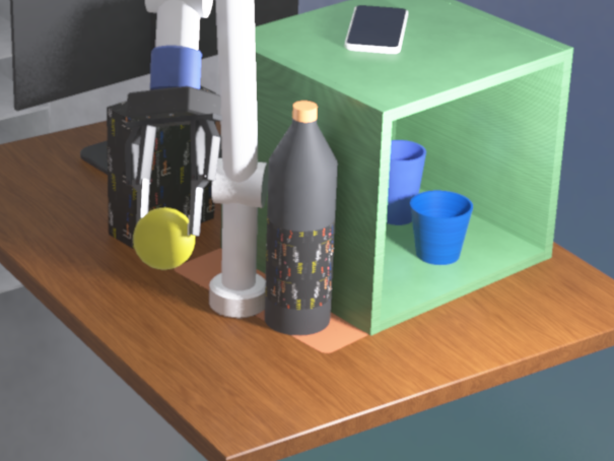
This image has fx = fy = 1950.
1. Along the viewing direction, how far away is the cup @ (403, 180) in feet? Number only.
9.1
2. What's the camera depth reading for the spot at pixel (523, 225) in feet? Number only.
9.2
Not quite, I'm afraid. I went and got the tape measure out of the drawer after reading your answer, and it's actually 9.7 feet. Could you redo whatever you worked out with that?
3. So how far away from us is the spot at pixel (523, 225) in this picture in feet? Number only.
9.7
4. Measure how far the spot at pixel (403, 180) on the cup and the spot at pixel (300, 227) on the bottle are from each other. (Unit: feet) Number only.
1.2
